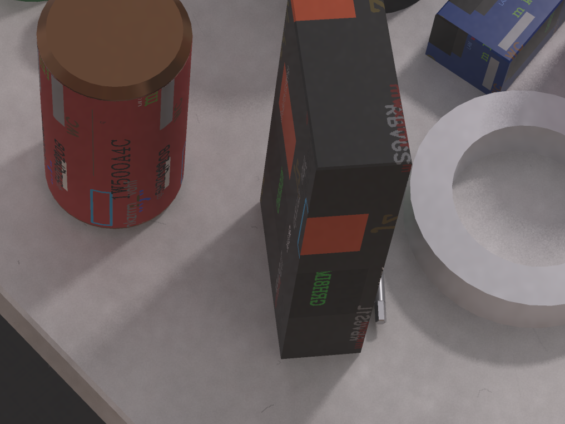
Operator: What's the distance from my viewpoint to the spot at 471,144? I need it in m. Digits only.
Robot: 0.908
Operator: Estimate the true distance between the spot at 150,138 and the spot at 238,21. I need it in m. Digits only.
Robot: 0.149
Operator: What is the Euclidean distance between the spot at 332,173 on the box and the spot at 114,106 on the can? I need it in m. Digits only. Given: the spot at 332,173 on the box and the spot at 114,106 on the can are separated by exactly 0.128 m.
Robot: 0.128
